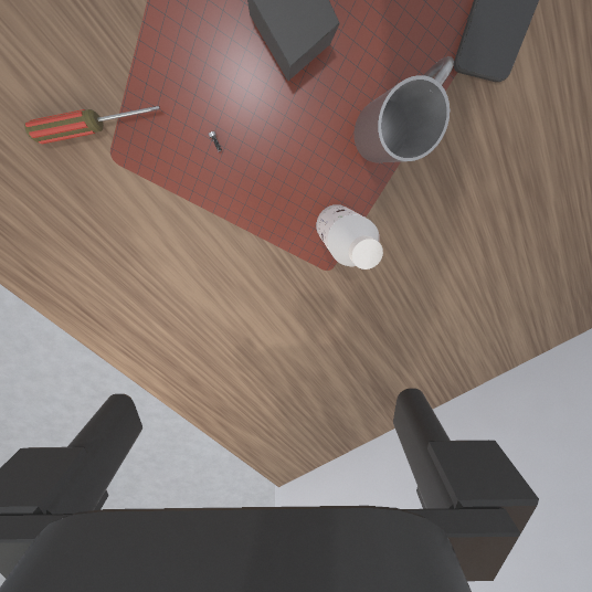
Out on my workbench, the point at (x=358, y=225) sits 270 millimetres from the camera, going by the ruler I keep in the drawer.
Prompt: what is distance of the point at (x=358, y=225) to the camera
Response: 270 millimetres

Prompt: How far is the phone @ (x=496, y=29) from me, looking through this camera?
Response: around 292 millimetres

